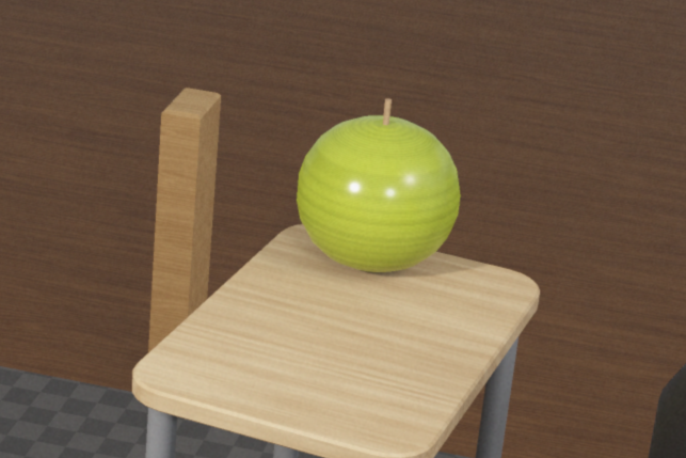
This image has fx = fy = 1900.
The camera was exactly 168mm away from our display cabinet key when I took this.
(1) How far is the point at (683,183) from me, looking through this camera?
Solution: About 3243mm
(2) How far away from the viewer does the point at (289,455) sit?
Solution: About 824mm
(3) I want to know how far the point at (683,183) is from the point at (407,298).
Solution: About 2565mm
